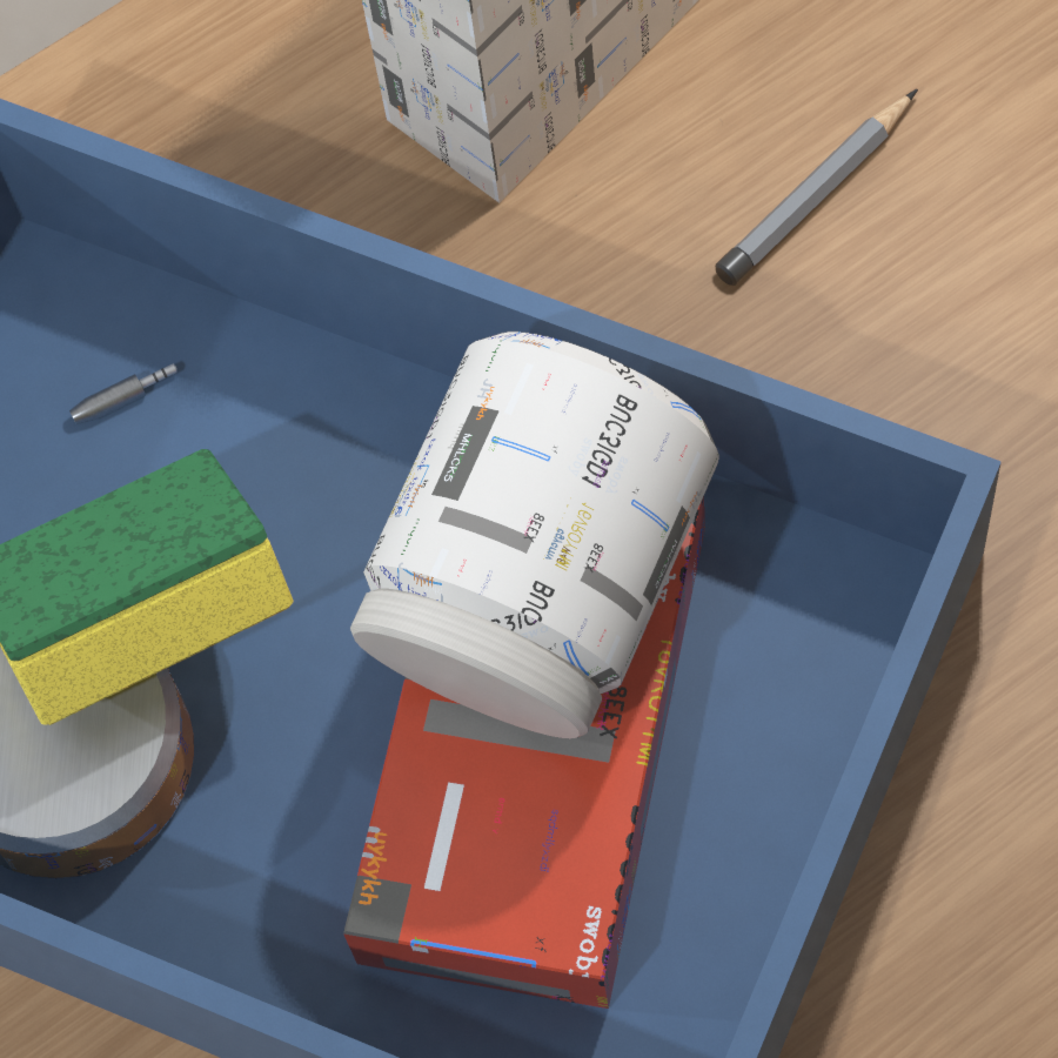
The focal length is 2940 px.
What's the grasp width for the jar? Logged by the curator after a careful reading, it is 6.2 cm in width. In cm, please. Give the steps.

True size: about 6.2 cm (your figure)
There's nothing to calculate: the width is 6.2 cm.
